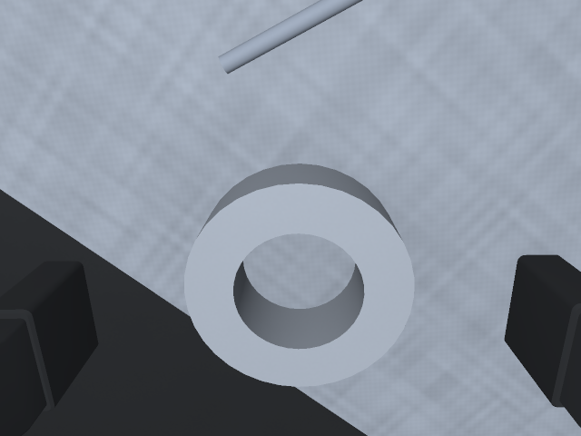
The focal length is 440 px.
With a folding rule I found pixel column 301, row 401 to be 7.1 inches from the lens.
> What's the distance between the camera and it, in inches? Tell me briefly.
The range from the camera to pixel column 301, row 401 is 7.1 inches.
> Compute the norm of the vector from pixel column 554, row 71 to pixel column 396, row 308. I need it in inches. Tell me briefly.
Pixel column 554, row 71 and pixel column 396, row 308 are 3.4 inches apart.
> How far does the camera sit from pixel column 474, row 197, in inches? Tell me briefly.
The distance between the lens and pixel column 474, row 197 is 5.8 inches.
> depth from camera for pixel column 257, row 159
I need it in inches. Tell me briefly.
Seen from the camera, pixel column 257, row 159 lies at a depth of 5.7 inches.
